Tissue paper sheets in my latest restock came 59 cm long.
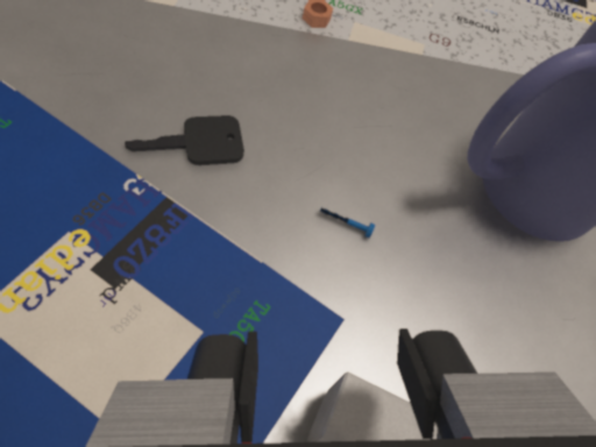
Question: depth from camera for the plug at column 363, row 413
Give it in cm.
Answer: approx. 16.2 cm

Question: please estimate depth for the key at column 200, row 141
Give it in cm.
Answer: approx. 24.5 cm

